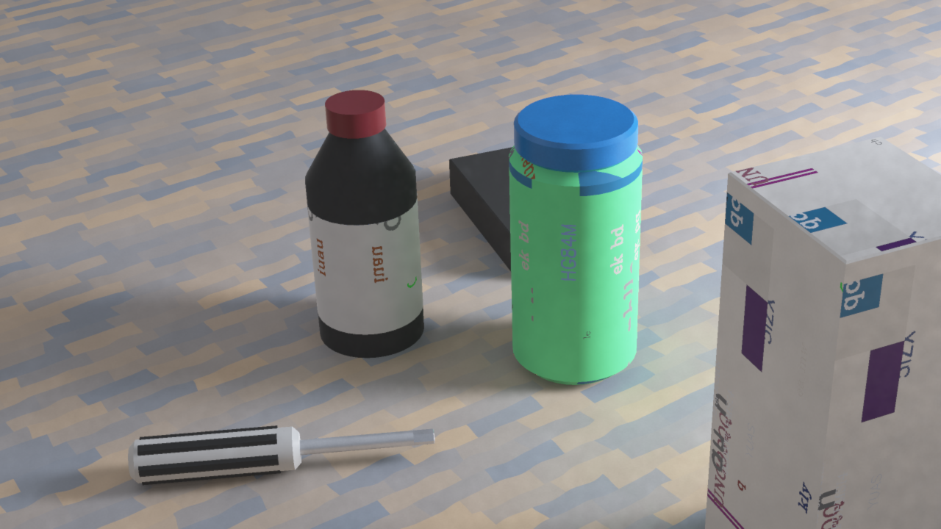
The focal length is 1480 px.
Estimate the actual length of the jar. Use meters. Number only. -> 0.146
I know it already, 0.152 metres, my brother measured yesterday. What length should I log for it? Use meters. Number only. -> 0.152
